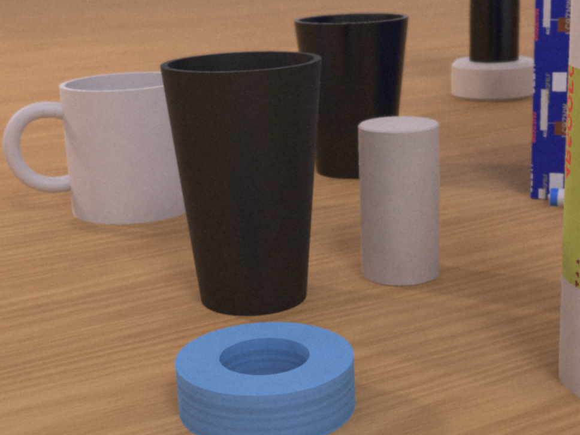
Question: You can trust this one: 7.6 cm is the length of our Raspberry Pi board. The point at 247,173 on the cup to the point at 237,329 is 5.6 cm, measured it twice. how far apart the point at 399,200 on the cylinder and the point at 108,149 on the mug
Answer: roughly 15.4 cm

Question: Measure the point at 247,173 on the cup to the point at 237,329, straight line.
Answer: 5.6 cm

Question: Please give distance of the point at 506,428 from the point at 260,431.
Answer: roughly 6.3 cm

